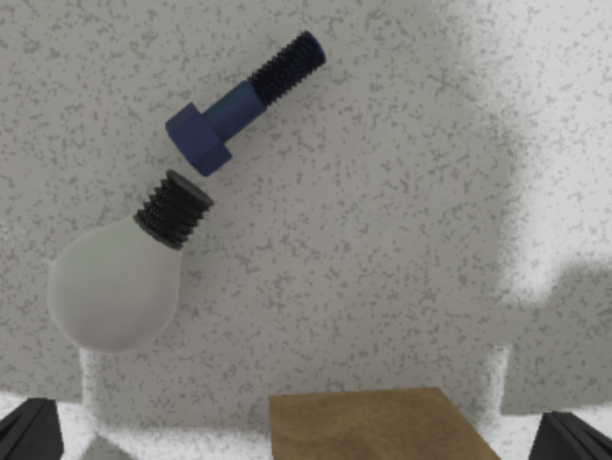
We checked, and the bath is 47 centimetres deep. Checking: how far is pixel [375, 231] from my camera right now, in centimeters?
10.6 centimeters.
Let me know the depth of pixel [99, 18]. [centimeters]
9.4 centimeters.
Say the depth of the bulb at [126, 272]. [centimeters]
7.7 centimeters.
